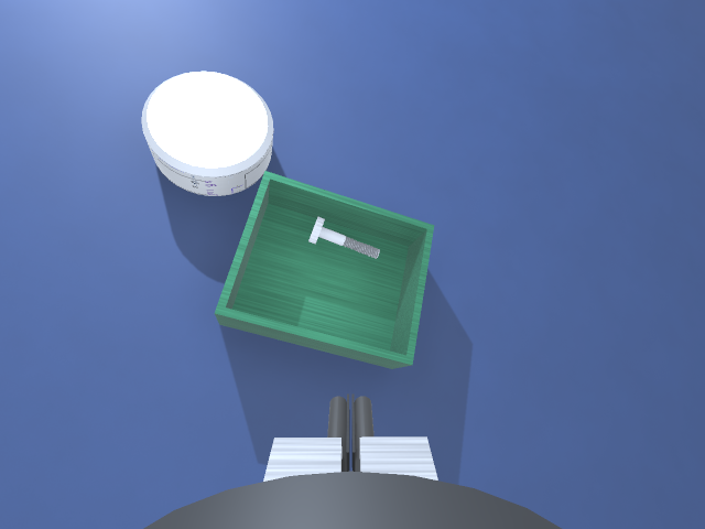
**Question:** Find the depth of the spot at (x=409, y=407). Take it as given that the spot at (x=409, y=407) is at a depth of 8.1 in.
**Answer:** 8.1 in

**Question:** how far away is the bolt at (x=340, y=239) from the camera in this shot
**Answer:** about 8.4 in

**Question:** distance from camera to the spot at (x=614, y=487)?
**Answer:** about 8.6 in

